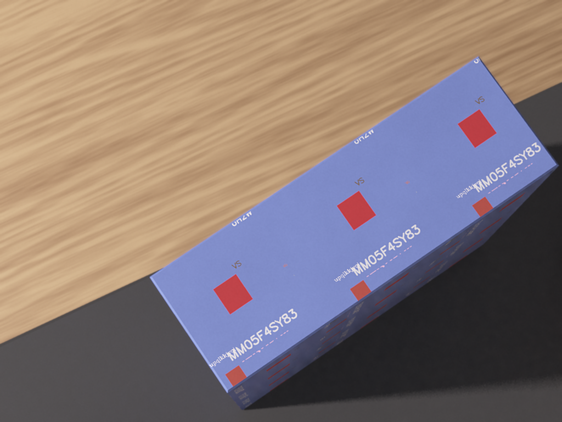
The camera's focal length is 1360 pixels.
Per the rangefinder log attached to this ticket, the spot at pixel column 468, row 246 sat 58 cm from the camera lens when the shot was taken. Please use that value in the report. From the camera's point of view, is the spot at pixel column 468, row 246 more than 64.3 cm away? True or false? false
